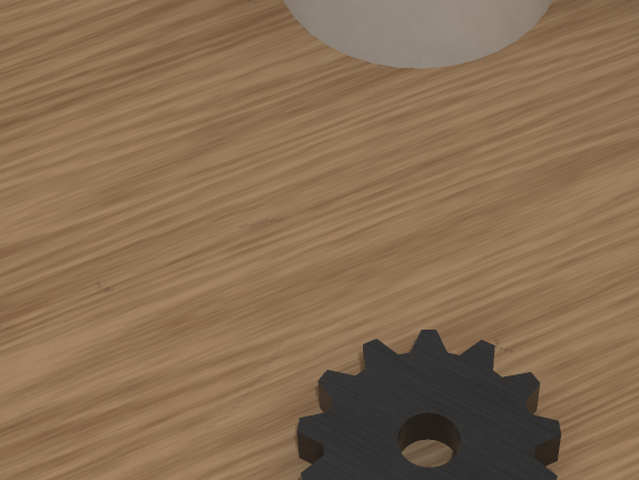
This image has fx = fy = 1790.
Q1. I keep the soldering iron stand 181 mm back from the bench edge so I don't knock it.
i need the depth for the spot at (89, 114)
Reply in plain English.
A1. Measured from the camera, the spot at (89, 114) is 408 mm away.

